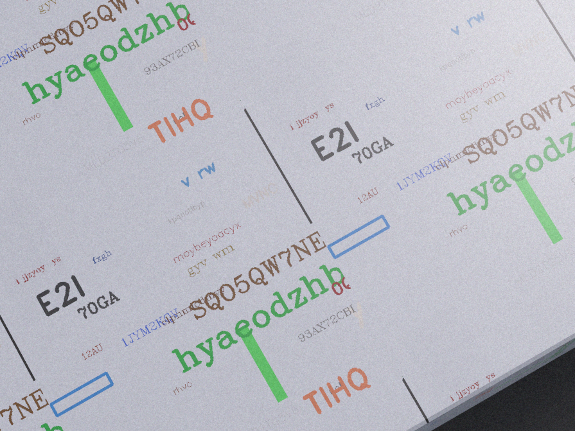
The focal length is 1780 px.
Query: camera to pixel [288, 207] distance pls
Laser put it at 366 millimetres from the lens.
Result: 366 millimetres
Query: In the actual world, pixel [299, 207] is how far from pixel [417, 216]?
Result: 24 millimetres
